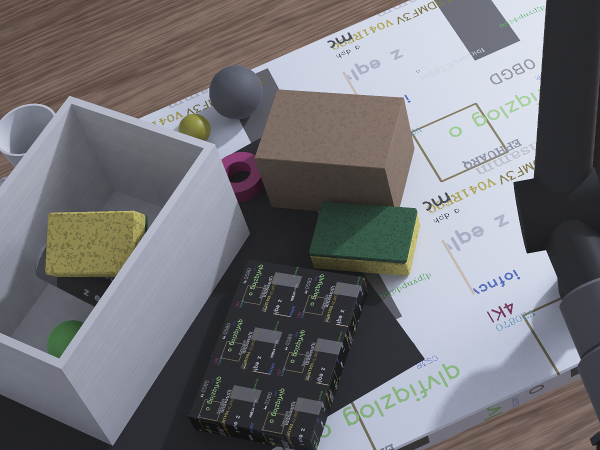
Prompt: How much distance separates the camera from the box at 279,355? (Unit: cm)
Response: roughly 152.7 cm

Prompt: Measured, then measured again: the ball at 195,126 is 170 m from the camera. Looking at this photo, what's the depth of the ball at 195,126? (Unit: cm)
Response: That 170 m doesn't fit this picture. I'd estimate 173.3 cm.

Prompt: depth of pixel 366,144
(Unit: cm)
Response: roughly 158.8 cm

